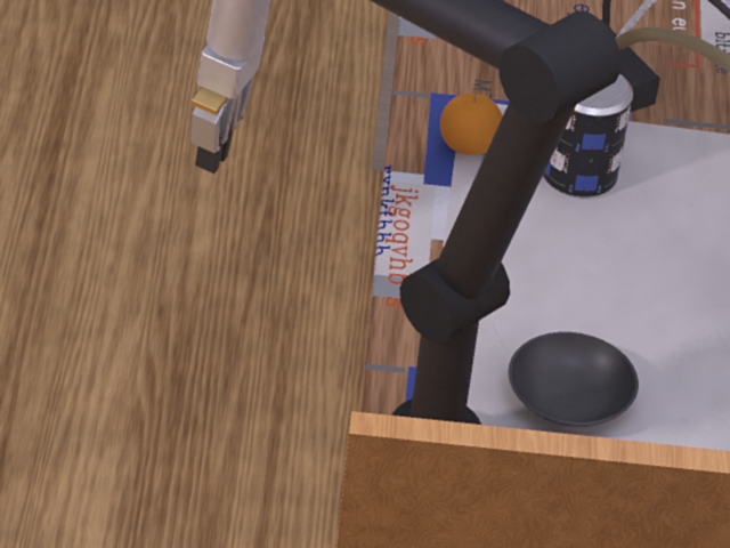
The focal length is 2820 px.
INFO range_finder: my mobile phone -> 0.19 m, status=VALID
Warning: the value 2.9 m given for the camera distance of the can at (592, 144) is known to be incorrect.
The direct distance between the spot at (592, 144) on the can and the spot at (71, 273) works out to 1.2 m.
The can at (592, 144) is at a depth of 2.6 m.
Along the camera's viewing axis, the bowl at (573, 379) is 2.5 m out.
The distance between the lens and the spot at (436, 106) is 2.8 m.
